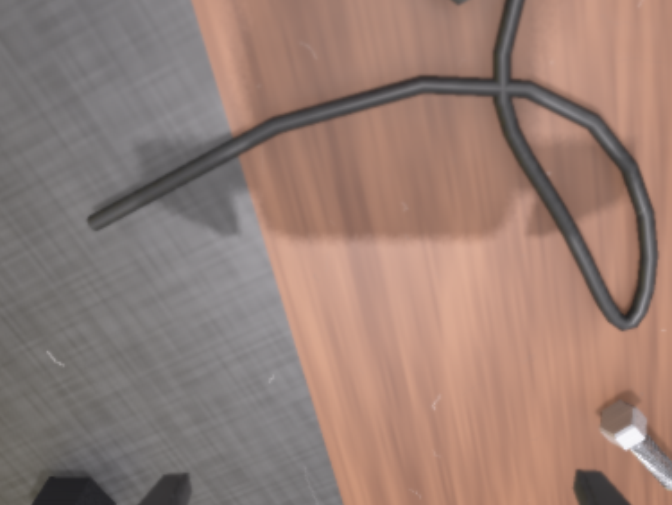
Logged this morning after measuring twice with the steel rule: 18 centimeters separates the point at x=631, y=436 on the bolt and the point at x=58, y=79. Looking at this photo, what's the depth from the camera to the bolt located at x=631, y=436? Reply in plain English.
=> That's 17 centimeters.
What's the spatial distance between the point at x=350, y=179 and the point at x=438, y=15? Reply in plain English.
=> 5 centimeters
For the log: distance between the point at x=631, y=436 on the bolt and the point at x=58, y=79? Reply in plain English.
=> I get 18 centimeters.
